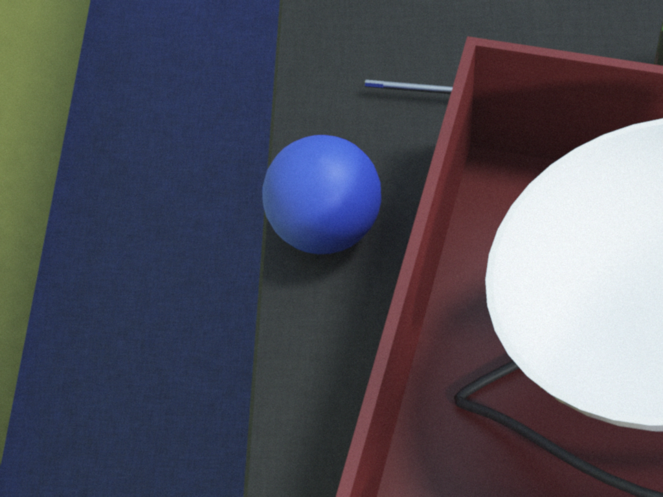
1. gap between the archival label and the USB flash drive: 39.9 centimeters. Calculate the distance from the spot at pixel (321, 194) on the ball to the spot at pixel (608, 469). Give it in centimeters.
17.6
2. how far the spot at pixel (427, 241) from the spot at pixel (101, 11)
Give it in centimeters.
130.9
